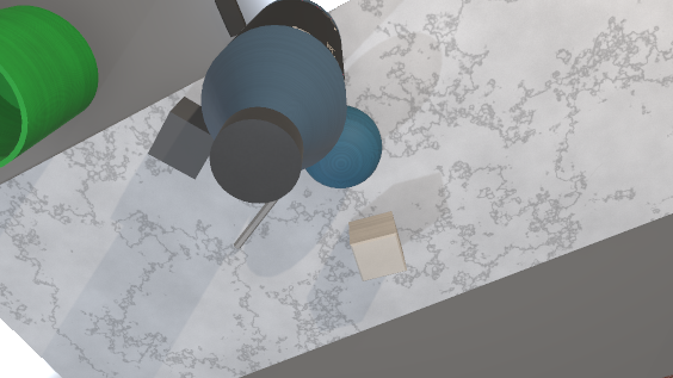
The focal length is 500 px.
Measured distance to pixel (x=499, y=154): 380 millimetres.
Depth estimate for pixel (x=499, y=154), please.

The answer is 380 millimetres.

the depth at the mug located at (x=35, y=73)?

The depth is 280 millimetres.

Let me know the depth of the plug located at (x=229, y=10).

329 millimetres from the camera.

